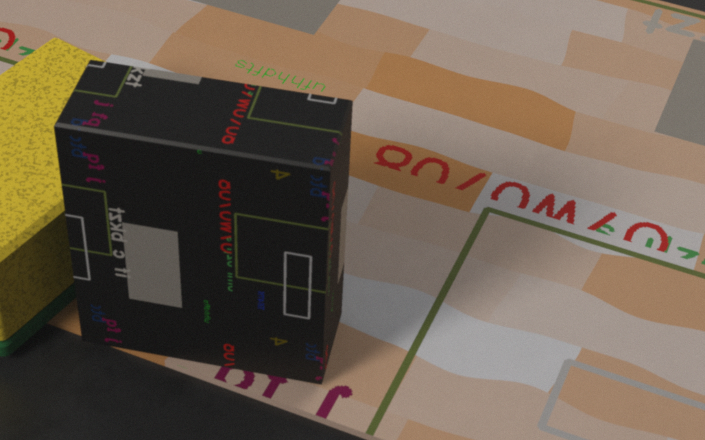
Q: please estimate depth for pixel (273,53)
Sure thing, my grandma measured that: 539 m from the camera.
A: I think there's been a mix-up: it looks like 539 mm, not 539 m.
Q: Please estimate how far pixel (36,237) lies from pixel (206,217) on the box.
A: 58 mm
